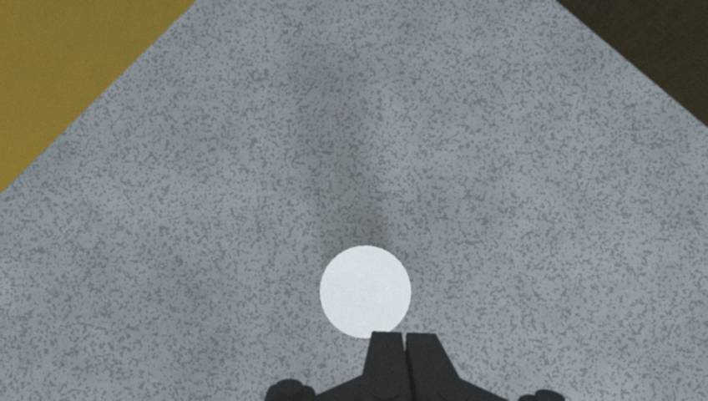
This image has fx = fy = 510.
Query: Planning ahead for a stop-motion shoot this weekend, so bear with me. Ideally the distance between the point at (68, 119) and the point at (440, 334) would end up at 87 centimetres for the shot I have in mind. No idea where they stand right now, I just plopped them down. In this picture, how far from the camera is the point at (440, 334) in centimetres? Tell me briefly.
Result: Maybe 28 centimetres.
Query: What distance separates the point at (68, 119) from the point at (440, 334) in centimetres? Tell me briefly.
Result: Just about 109.9 centimetres.
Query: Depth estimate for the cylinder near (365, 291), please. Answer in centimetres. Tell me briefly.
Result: It's 20.5 centimetres away.
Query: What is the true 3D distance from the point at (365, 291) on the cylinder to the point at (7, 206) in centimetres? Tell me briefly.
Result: I'd say 21.9 centimetres.
